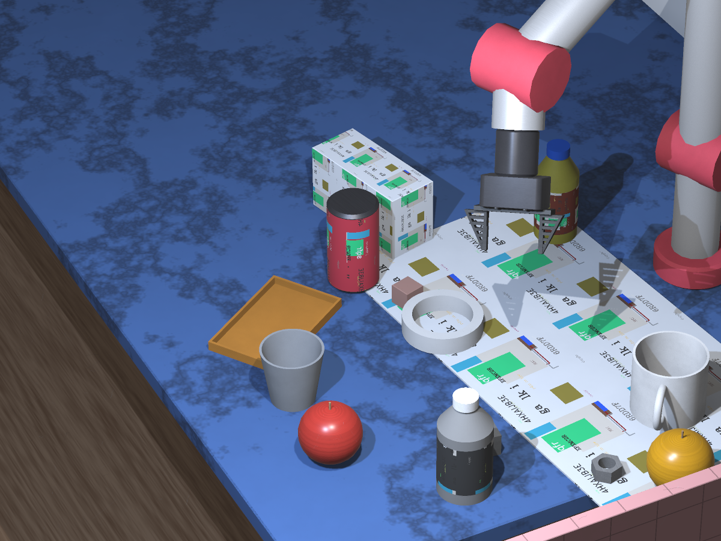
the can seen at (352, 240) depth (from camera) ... 12.4 feet.
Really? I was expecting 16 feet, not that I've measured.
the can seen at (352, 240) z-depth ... 12.4 feet.
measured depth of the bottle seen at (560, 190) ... 12.7 feet.
